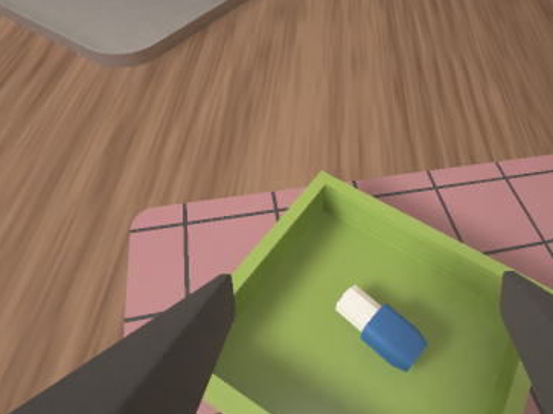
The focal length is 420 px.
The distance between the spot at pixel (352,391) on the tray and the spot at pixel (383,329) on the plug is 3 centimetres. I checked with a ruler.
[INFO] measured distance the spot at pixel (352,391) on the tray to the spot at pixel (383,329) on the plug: 3 centimetres
